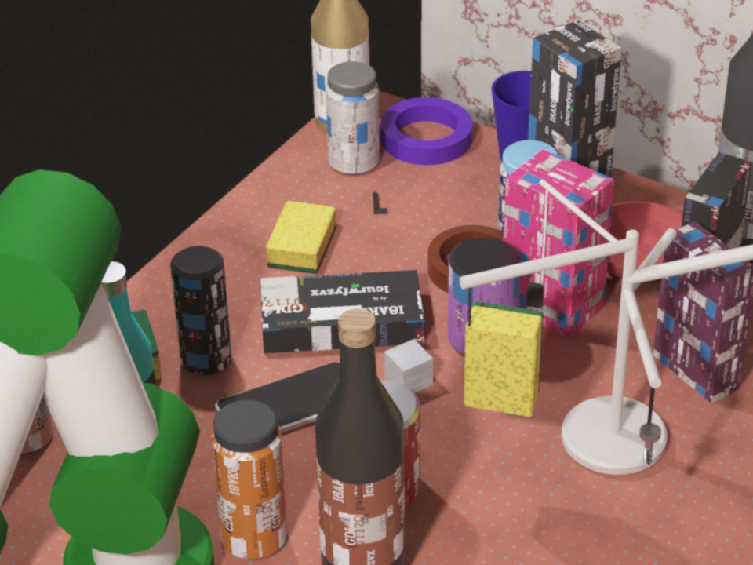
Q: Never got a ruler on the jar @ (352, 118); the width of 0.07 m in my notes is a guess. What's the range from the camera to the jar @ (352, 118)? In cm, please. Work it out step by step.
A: Actual size ≈ 5.9 cm
Opposite edges: (327, 118), (378, 117)
Size in the image = sqrt((378 - 327)^2 + (118 - 117)^2) = 51 px
Focal length ≈ 1840 px
Depth = focal length * actual size / size in the image = 1840 * 5.9 / 51 = 212.9 cm
